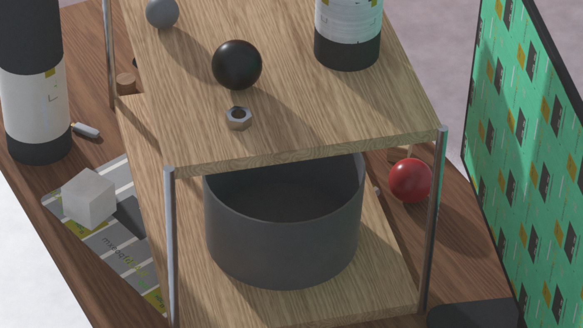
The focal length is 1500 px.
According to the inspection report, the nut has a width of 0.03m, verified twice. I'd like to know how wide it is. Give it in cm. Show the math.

Physical size = 3.0 cm (your figure)
There's nothing to calculate: the width is 3.0 cm.
